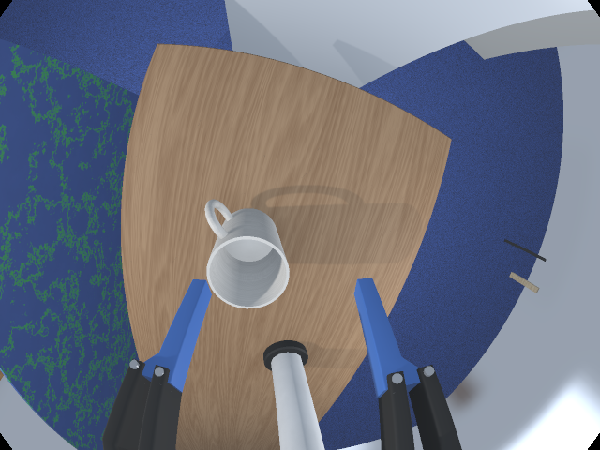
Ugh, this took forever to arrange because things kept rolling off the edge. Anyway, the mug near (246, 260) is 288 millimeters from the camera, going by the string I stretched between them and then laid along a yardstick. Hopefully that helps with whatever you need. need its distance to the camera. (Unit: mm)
288 millimeters
